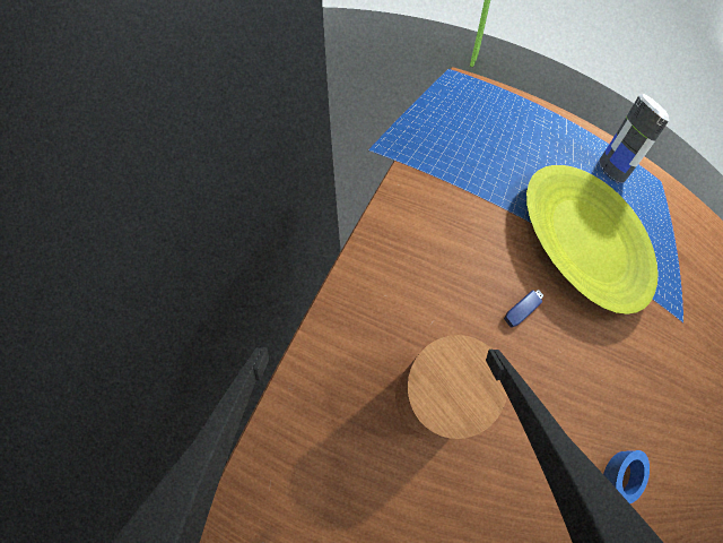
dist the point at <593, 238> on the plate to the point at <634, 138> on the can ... 17.1 cm.
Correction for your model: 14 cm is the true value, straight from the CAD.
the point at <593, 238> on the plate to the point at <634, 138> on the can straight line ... 14 cm.
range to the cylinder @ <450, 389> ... 12.4 cm.
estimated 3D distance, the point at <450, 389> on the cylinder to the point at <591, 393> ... 13.2 cm.
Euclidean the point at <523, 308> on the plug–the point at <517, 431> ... 8.2 cm.
